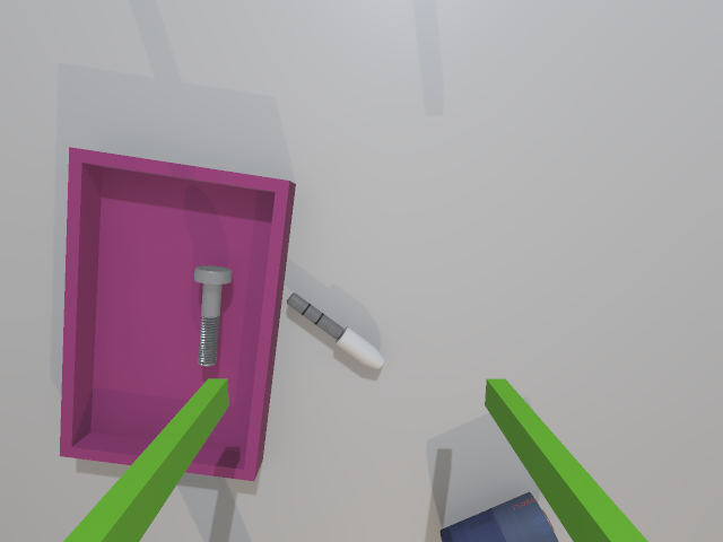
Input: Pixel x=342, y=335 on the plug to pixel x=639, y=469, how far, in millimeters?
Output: 170 millimetres
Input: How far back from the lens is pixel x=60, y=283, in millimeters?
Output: 168 millimetres
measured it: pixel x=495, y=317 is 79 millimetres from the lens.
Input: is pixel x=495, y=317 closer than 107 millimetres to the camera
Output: yes
